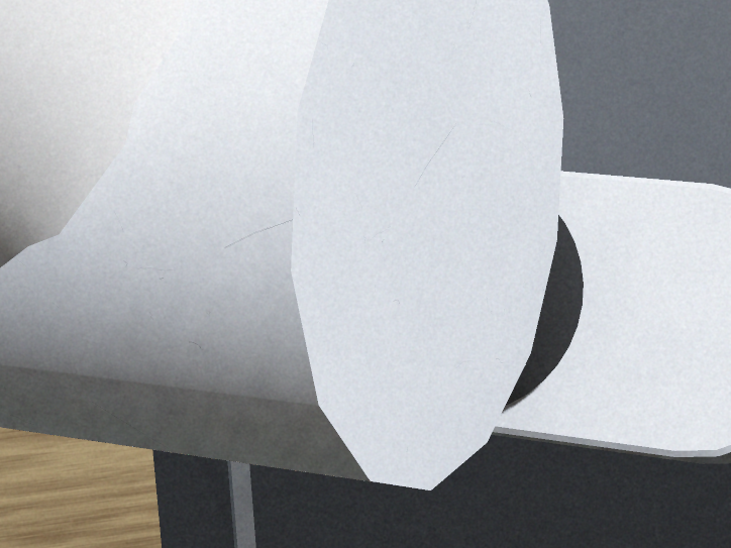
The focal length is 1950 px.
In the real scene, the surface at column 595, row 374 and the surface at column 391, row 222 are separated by 139 mm, point to point.
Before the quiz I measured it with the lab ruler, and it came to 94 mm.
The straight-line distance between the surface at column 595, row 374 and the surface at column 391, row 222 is 94 mm.
